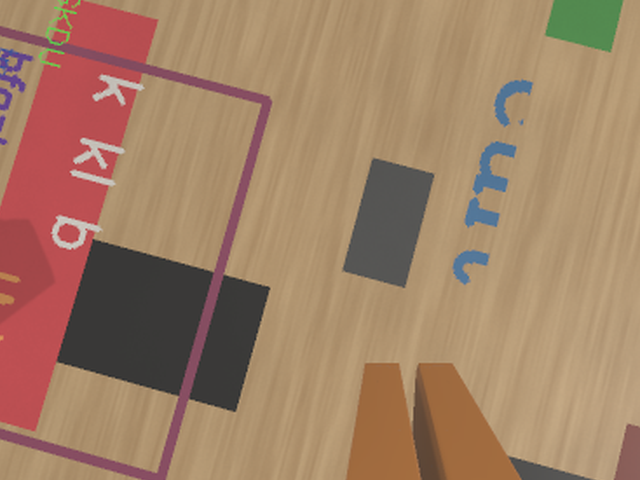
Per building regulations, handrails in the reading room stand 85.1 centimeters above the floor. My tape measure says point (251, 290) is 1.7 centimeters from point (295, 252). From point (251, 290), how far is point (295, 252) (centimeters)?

1.7 centimeters.

